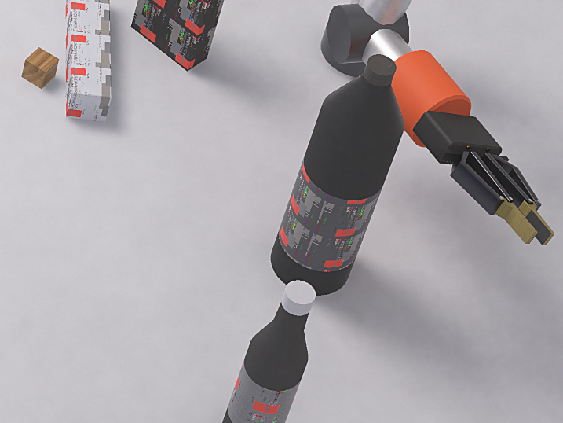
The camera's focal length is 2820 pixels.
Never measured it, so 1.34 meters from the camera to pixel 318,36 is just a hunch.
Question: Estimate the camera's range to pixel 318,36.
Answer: Pixel 318,36 sits about 3.3 meters away.

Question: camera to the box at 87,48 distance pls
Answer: Close to 3.15 meters.

